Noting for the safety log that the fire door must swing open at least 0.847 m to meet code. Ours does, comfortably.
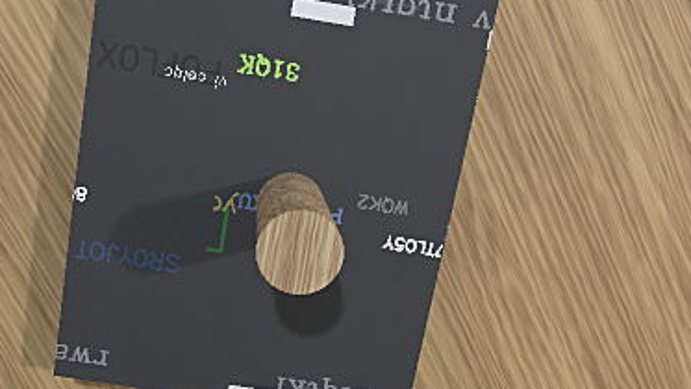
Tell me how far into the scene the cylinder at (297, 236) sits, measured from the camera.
0.226 m
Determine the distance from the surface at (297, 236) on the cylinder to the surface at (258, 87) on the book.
0.083 m
